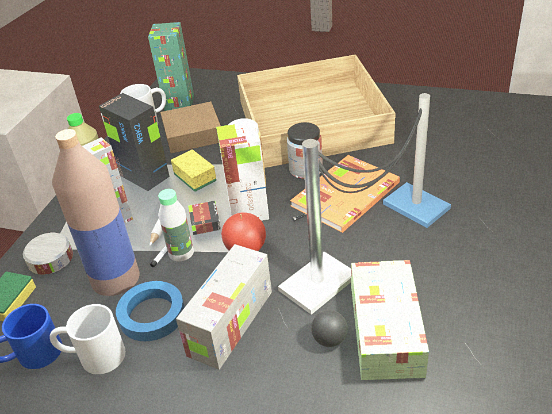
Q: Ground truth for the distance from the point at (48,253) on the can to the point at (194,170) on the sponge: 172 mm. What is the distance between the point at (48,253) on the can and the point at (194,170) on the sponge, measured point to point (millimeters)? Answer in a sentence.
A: Measured point to point, the point at (48,253) on the can and the point at (194,170) on the sponge are 172 mm apart.
